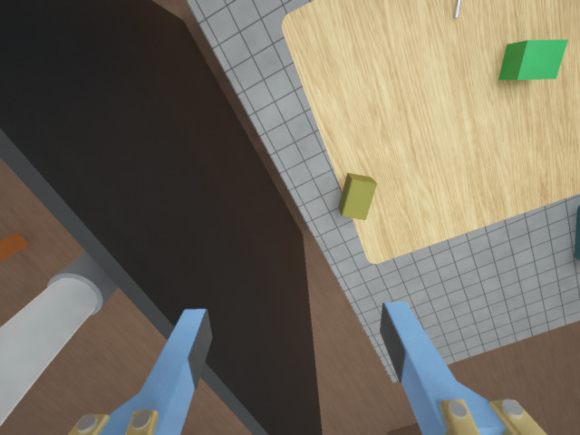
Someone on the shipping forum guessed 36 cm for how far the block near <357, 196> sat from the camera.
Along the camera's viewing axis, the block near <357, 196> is 41 cm out.
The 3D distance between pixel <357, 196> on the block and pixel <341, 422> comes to 213 cm.
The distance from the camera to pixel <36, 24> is 35 cm.
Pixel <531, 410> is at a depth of 194 cm.
